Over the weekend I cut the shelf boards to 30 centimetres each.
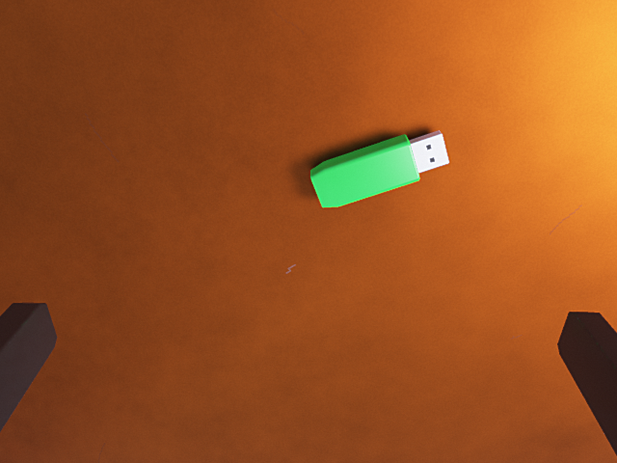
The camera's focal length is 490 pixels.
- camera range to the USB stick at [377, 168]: 17.8 centimetres
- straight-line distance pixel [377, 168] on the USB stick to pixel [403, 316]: 7.9 centimetres
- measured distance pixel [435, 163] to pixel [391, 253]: 4.5 centimetres
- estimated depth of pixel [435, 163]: 17.9 centimetres
